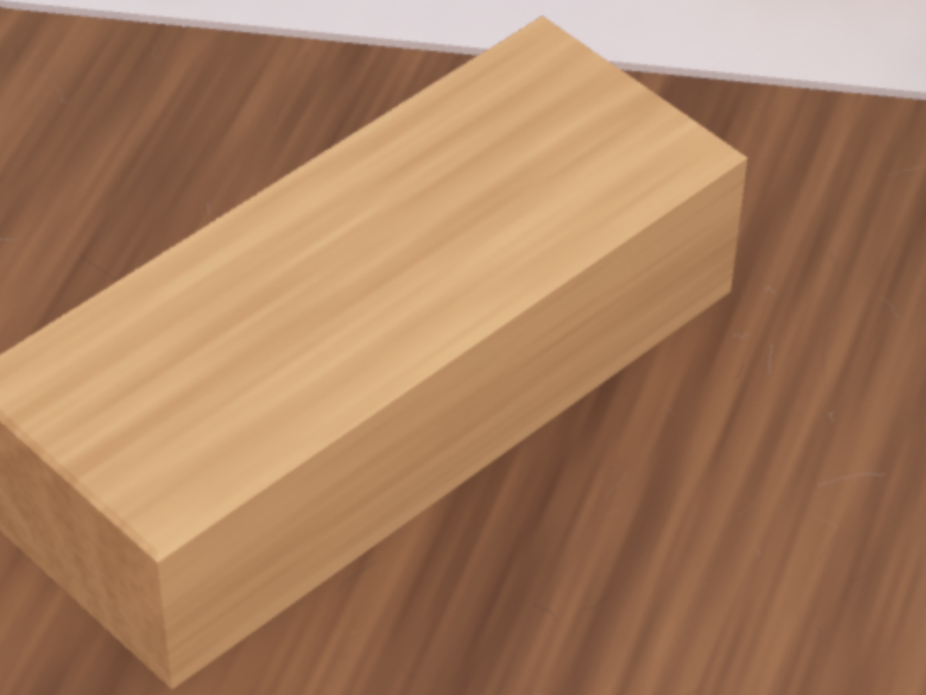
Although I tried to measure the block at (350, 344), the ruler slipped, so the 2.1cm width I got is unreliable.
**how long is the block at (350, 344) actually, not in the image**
Along its longest axis, the block at (350, 344) measures 12.5cm.

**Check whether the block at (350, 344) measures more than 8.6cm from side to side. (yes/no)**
No.

